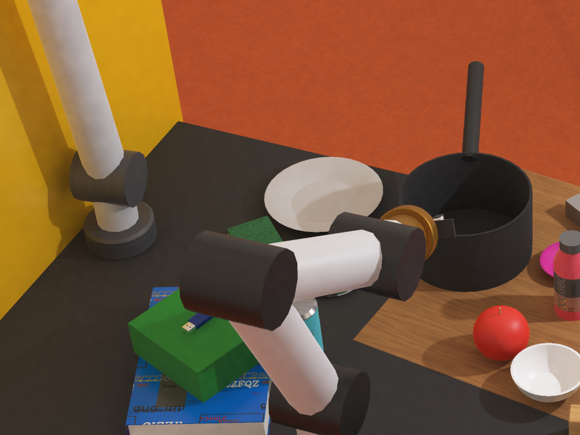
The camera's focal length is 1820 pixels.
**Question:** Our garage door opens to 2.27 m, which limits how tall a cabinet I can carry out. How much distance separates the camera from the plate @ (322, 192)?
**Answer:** 2.49 m

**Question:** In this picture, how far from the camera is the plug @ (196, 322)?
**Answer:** 2.18 m

